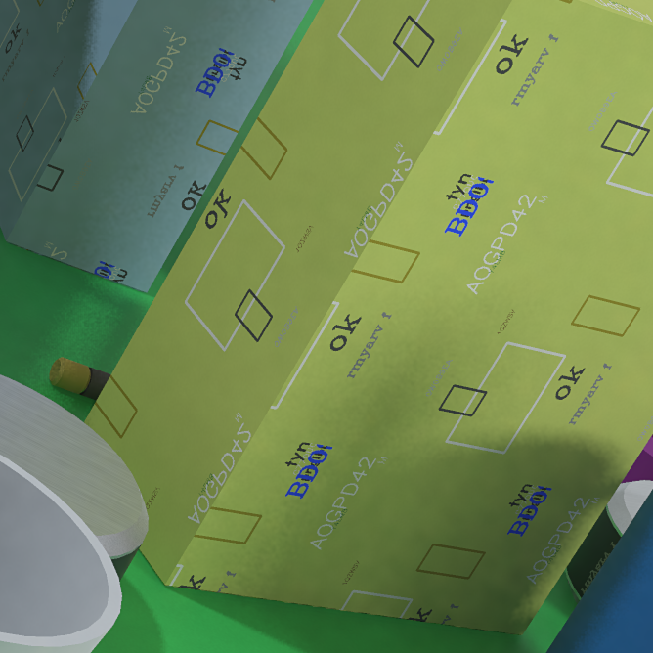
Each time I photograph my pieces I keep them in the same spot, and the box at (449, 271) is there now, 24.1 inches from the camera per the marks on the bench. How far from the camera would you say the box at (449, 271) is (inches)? The depth is 24.1 inches.
